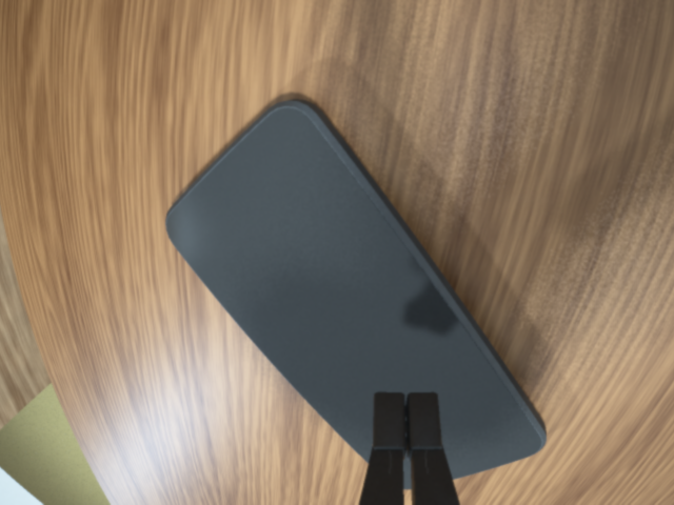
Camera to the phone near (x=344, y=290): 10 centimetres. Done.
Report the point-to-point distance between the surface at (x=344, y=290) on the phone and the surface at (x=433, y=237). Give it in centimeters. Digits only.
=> 2.4
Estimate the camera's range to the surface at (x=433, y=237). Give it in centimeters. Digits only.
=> 9.4
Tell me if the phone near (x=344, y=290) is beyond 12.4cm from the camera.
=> nope
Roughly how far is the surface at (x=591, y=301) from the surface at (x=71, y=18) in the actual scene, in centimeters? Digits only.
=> 16.3
